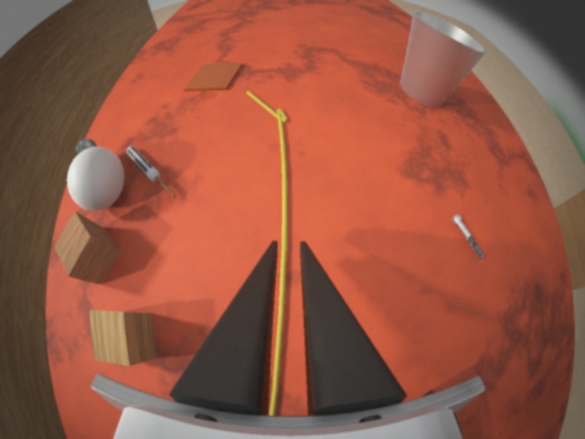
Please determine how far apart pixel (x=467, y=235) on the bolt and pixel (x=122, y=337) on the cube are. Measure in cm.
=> approx 26.6 cm
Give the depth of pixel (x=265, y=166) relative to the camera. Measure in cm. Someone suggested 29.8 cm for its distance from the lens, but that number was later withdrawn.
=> Estimated at 18.2 cm.
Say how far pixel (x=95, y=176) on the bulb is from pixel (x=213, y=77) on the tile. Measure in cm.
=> It comes to 18.1 cm.
